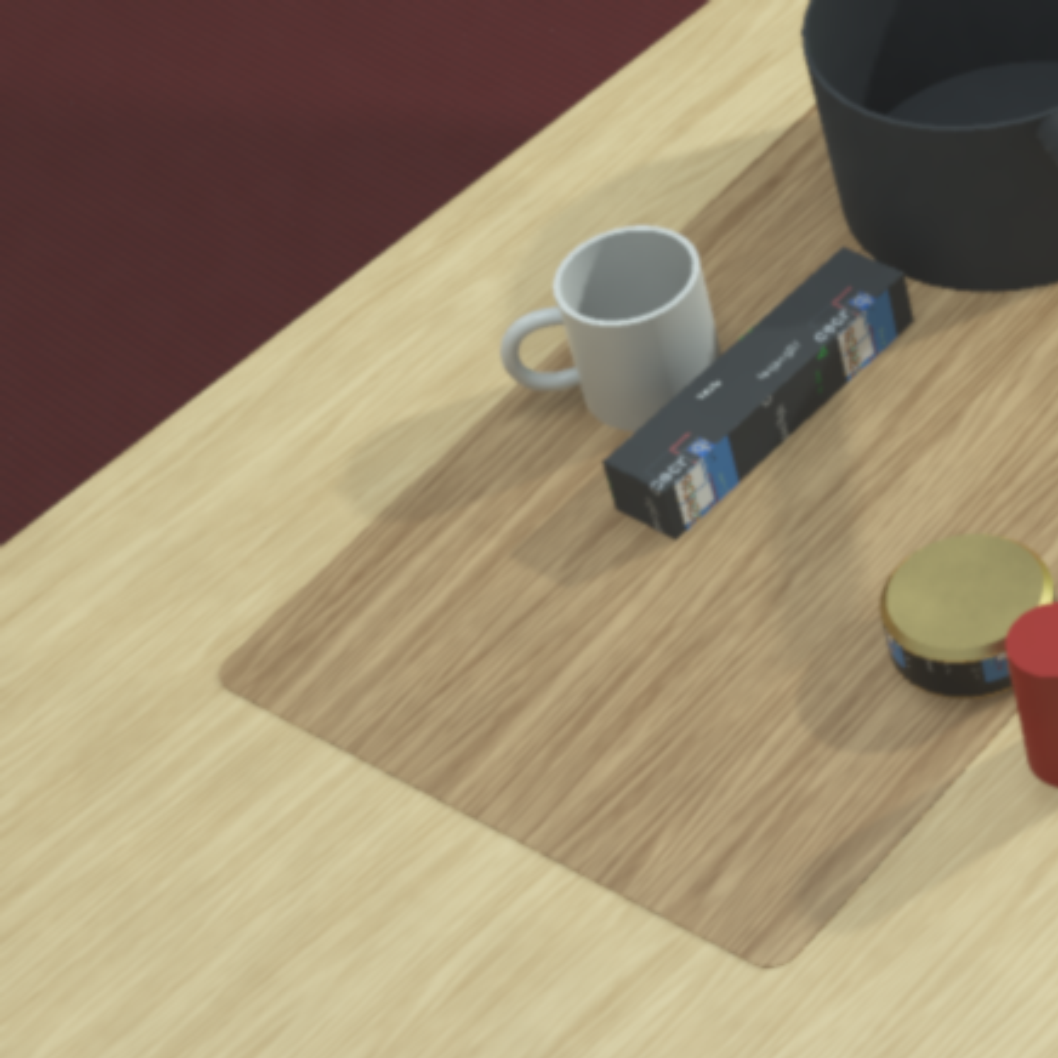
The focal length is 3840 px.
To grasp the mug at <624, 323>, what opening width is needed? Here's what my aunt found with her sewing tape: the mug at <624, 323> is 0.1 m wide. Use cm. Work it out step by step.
Physical span ~ 10.0 cm (from the question)
Answer: 10.0 cm
